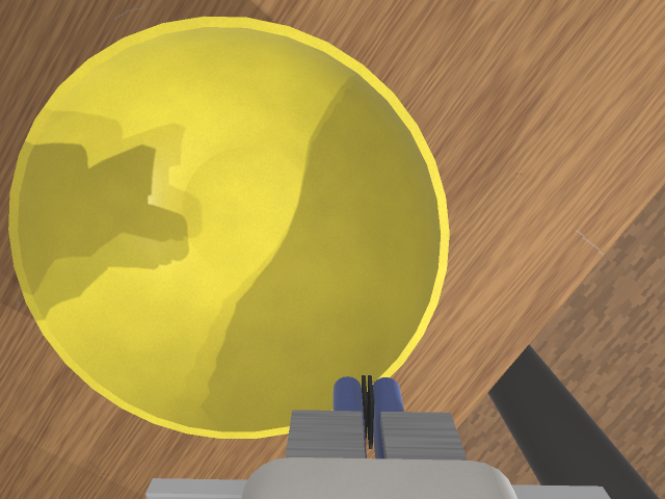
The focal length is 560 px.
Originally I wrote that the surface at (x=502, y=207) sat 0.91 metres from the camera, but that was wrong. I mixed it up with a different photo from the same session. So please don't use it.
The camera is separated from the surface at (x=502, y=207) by 0.25 metres.
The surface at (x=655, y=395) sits 1.25 metres from the camera.
